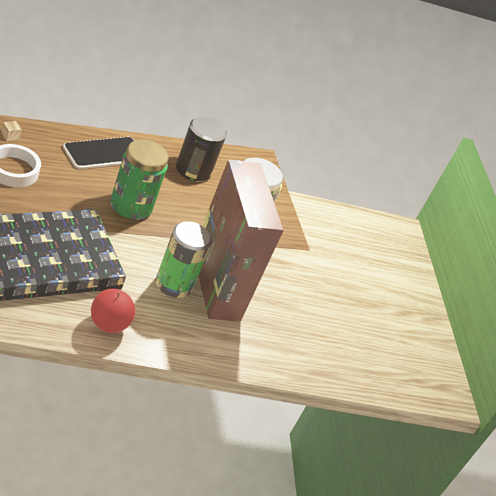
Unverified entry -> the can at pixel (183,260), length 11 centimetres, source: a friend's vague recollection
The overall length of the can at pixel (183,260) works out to 13 centimetres.
